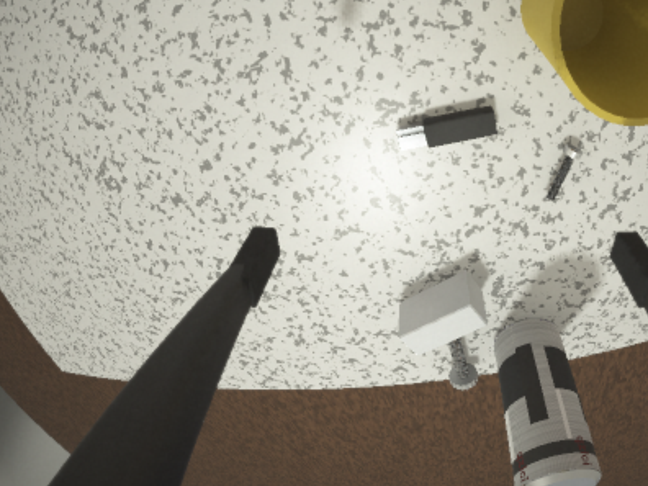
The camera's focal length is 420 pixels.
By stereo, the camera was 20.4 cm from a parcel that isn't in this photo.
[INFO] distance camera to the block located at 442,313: 25.3 cm.
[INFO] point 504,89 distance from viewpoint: 19.5 cm.
